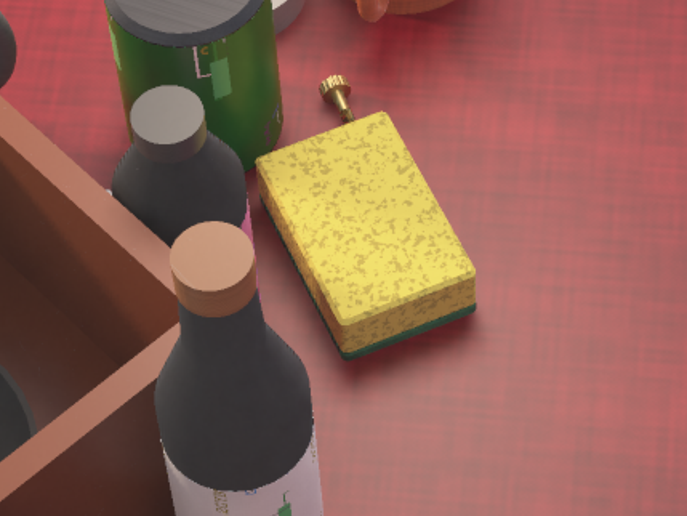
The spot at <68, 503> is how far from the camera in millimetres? 1074
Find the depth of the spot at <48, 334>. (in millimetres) 1216
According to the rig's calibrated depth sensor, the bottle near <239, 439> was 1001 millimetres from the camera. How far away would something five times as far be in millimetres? 5005
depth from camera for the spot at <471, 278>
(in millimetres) 1177
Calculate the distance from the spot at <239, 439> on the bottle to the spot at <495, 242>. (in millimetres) 257
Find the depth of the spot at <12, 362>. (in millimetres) 1194
